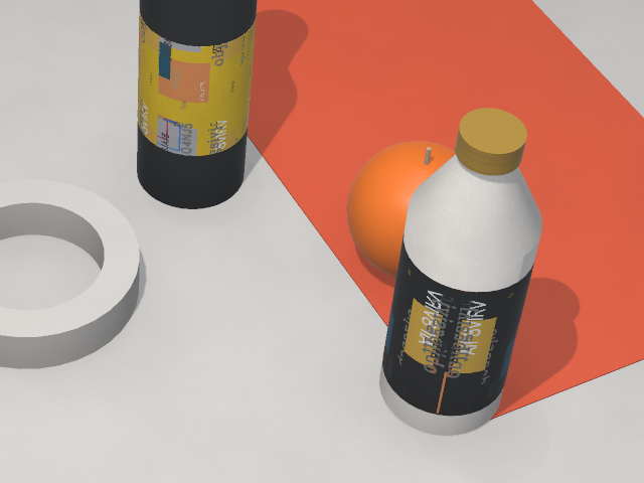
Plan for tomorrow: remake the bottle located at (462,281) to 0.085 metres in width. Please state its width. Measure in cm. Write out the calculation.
Distance ≈ 82.9 cm
Opposite edges: (399, 255), (528, 286)
Size in pixels = √((528 − 399)² + (286 − 255)²) = 133 px
Focal length ≈ 1790 px
True size = distance × size in pixels / focal length = 82.9 × 133 / 1790 = 6.2 cm
